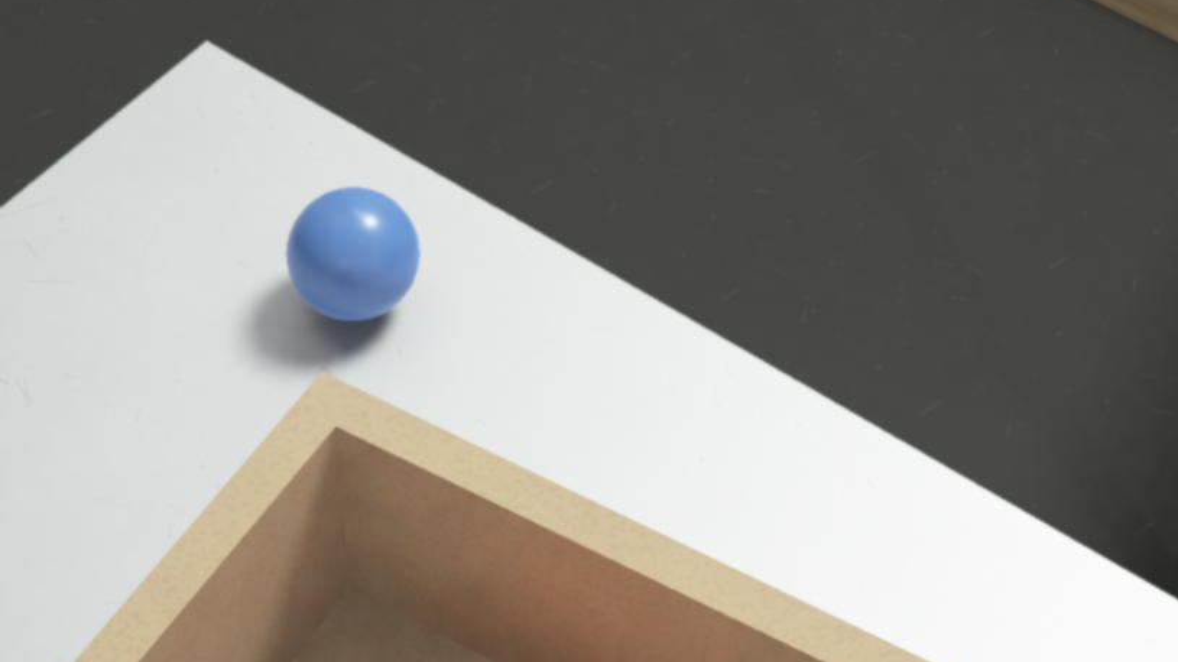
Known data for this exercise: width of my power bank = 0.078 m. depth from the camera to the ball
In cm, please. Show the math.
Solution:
Real span ≈ 3.9 cm
Edge pixels: (286, 253), (419, 253)
Apparent span = 419 − 286 = 133 px
Focal length ≈ 3110 px
Distance = focal length × real span / apparent span = 3110 × 3.9 / 133 = 91.2 cm
